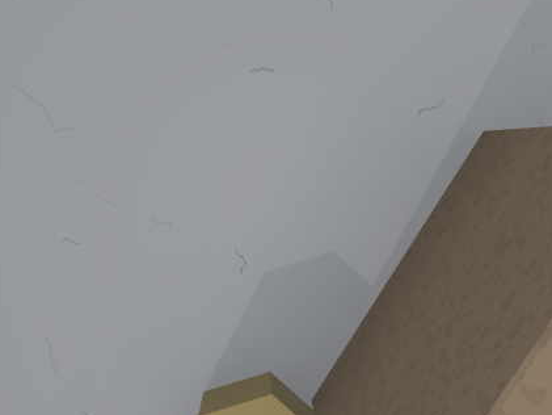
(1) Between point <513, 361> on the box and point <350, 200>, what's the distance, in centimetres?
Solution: 8.2 cm
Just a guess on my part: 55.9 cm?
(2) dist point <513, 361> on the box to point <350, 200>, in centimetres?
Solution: 8.2 cm
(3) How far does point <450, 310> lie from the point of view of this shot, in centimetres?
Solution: 12.9 cm
